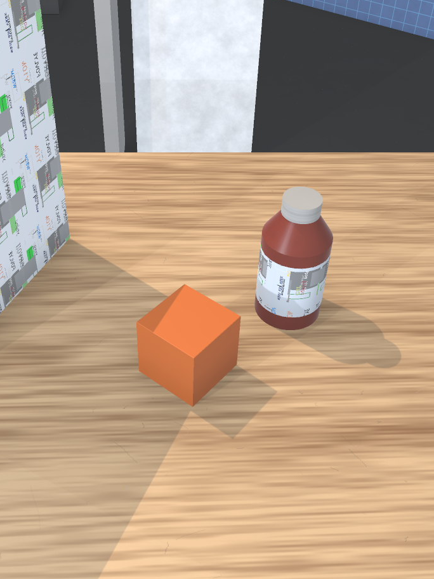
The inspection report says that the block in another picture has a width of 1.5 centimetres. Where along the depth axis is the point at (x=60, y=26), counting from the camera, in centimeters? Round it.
approximately 303 centimetres
